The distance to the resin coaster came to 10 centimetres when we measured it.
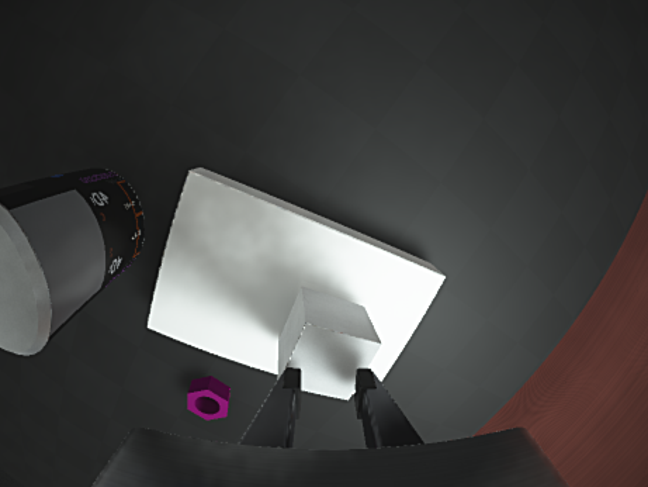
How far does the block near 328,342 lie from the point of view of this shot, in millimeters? about 152 millimetres
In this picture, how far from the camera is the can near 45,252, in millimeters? about 90 millimetres
